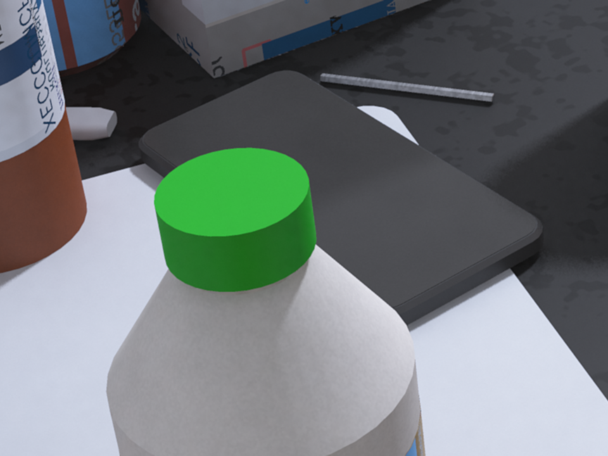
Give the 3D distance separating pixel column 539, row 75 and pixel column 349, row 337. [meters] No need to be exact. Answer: 0.31 m
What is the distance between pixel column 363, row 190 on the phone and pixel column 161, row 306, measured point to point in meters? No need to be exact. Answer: 0.23 m
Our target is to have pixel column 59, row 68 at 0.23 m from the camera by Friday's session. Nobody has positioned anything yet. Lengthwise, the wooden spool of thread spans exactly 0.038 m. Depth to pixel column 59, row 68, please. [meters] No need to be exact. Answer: 0.69 m
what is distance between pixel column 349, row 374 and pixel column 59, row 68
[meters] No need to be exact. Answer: 0.35 m
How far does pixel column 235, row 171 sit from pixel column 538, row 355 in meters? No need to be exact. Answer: 0.19 m
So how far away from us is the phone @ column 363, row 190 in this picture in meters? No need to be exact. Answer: 0.59 m
